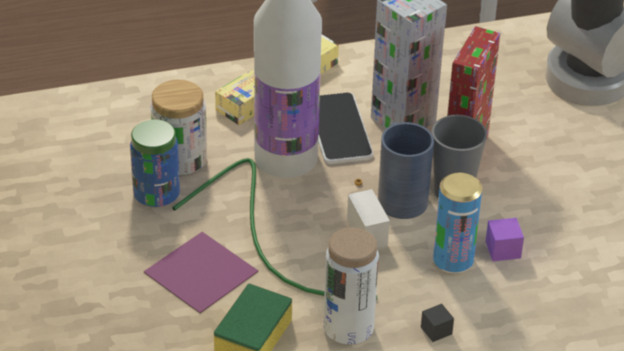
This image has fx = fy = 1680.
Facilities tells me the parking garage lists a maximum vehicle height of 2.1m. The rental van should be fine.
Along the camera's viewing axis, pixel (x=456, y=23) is 3.59m out.
